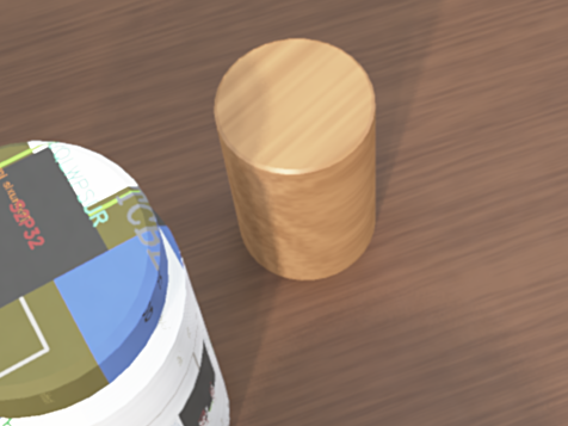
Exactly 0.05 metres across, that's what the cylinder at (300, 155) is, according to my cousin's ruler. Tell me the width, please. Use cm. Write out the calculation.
Actual size ≈ 5.0 cm (your figure)
There's nothing to calculate: the width is 5.0 cm.
